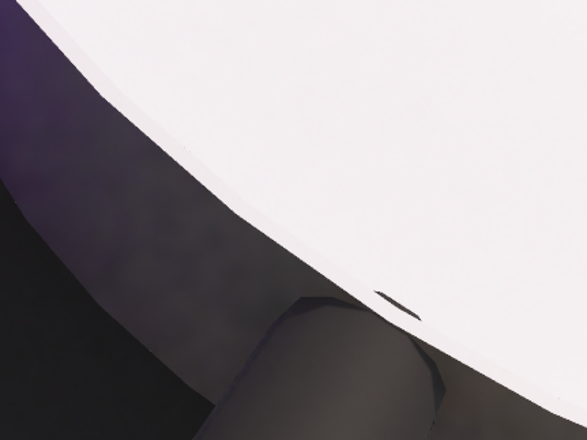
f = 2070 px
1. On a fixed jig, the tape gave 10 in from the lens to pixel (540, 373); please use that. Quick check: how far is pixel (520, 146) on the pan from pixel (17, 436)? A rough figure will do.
around 4 in
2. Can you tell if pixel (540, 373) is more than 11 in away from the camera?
nope
